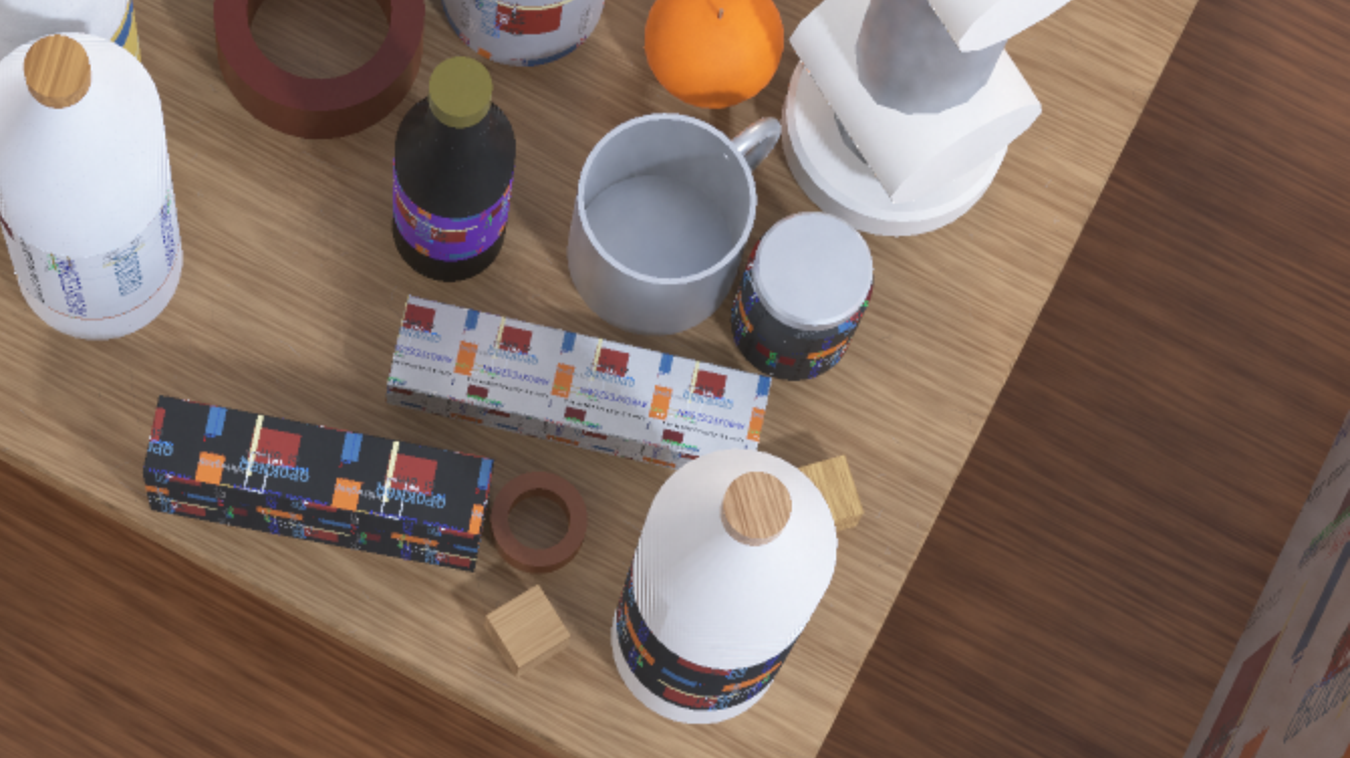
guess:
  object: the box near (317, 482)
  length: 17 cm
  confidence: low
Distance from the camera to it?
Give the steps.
Real size ≈ 17.0 cm
Edges: (148, 451), (485, 515)
Size in the image = sqrt((485 - 148)^2 + (515 - 451)^2) = 343 px
Focal length ≈ 3920 px
Distance = focal length * real size / size in the image = 3920 * 17.0 / 343 = 194.3 cm
